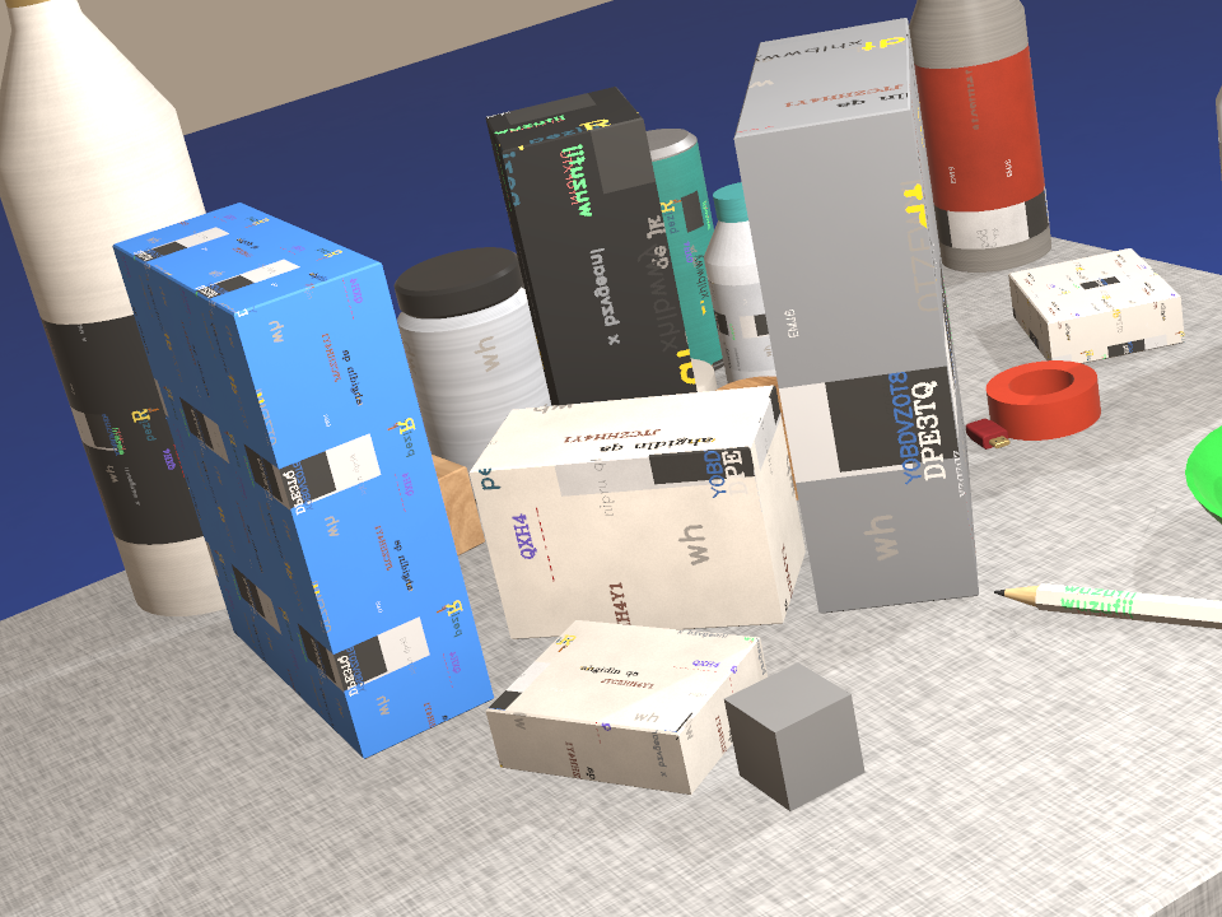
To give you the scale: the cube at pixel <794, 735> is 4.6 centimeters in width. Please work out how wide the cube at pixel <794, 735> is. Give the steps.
Real span = 4.6 cm, as given
Answer: 4.6 cm
